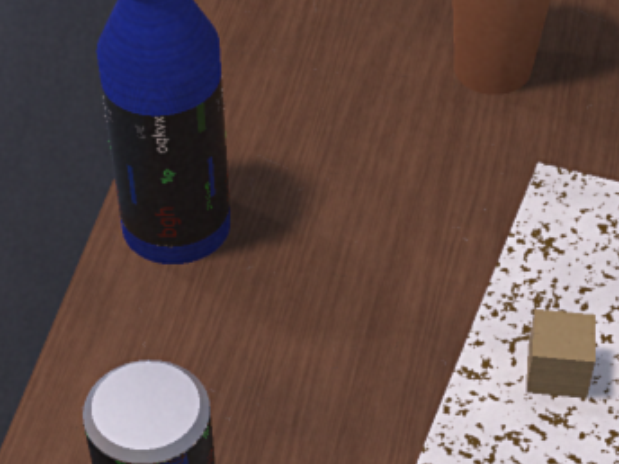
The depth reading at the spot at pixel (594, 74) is 971 mm.
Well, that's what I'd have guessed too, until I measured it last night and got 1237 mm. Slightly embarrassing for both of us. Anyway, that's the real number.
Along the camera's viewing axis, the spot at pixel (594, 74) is 1237 mm out.
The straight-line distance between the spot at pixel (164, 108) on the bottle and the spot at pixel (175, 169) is 56 mm.
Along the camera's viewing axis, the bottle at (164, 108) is 997 mm out.
